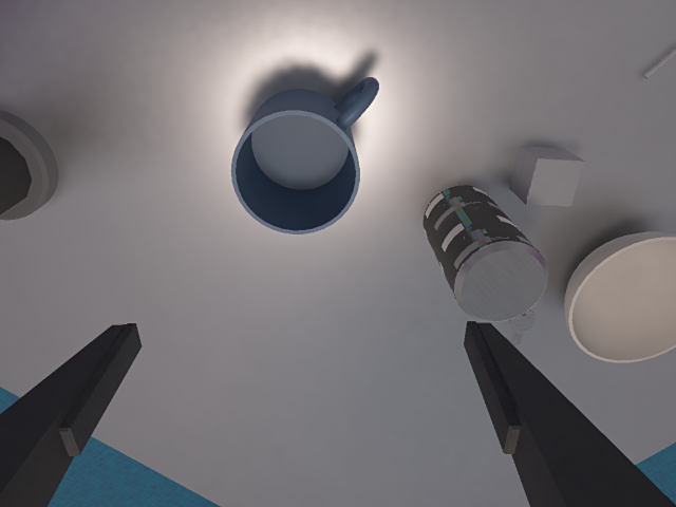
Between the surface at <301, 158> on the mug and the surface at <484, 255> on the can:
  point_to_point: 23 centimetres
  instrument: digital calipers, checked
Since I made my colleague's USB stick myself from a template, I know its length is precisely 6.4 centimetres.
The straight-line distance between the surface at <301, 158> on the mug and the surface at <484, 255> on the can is 23 centimetres.
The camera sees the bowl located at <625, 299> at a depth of 63 centimetres.
